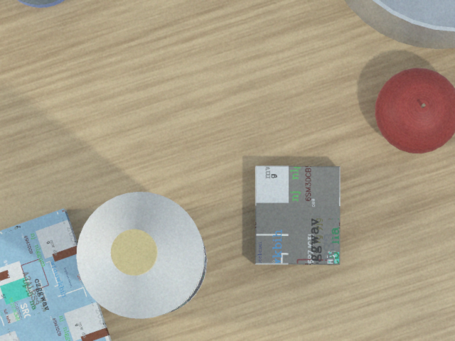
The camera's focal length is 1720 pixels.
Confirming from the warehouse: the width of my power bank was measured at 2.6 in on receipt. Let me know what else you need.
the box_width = 2.7 in
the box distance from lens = 55 in
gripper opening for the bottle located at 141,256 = 3.4 in
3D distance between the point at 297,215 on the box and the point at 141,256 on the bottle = 12.2 in
